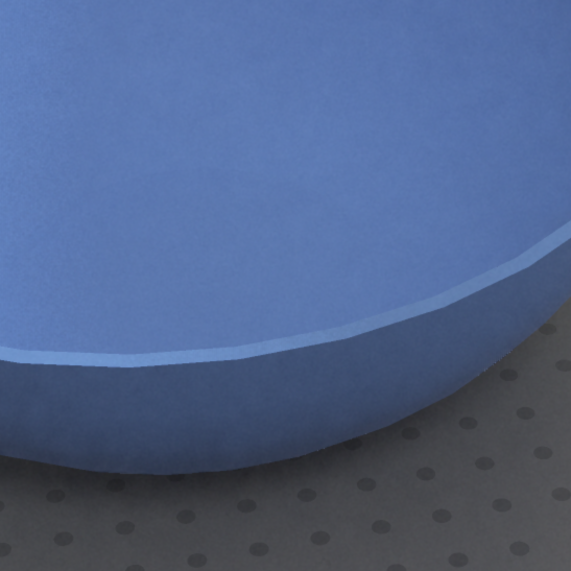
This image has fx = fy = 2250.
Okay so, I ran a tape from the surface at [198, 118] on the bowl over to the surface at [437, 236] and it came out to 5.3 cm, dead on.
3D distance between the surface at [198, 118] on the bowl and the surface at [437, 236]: 5.3 cm.
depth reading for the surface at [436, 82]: 37.9 cm.
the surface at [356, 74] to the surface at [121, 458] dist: 11.6 cm.
